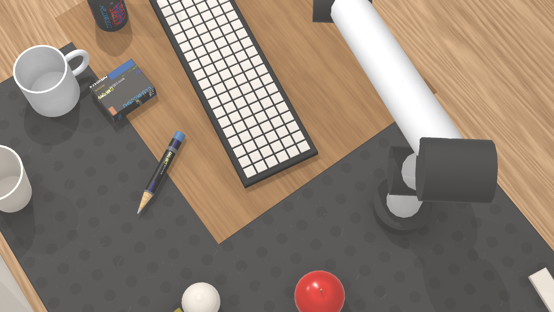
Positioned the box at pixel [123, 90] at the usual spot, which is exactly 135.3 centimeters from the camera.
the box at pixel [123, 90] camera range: 135.3 centimeters
